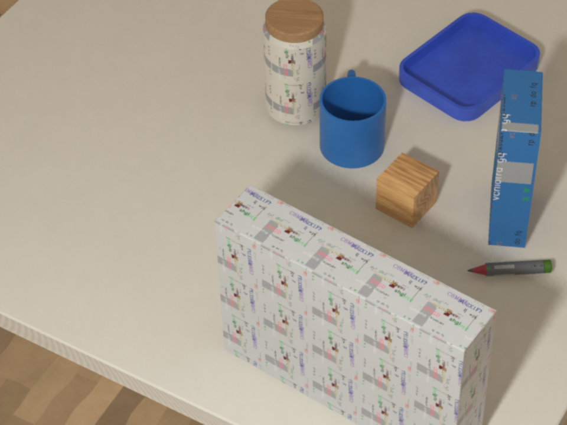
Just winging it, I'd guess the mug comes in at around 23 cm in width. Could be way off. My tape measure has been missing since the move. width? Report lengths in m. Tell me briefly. For the mug, the width is 0.08 meters.
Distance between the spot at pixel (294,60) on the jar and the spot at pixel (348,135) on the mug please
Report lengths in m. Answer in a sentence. The direct distance between the spot at pixel (294,60) on the jar and the spot at pixel (348,135) on the mug works out to 0.11 meters.
